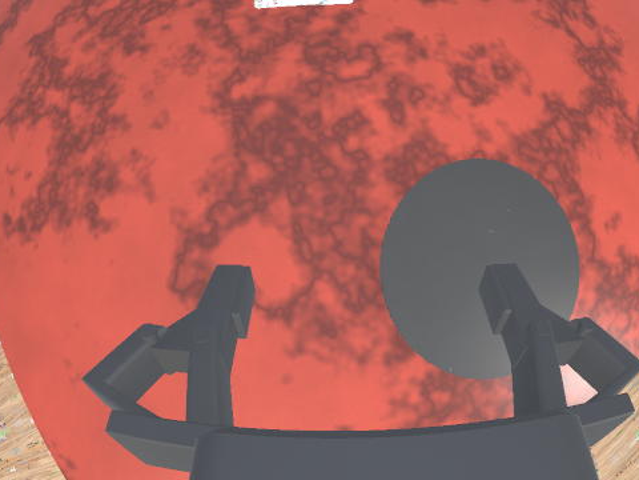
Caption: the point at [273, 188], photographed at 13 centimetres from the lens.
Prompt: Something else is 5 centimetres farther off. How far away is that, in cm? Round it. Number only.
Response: 18

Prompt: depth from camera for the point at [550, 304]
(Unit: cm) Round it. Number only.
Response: 12

